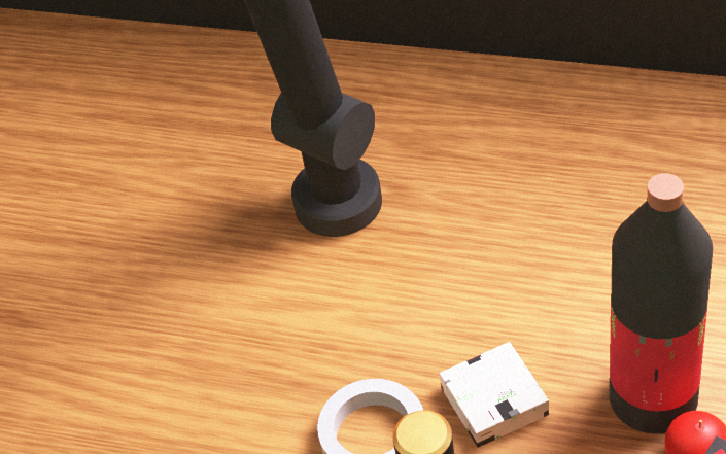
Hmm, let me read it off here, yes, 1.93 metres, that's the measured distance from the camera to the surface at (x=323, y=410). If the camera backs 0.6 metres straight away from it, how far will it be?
2.53 metres
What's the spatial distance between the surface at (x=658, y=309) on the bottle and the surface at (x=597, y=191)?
0.52 metres
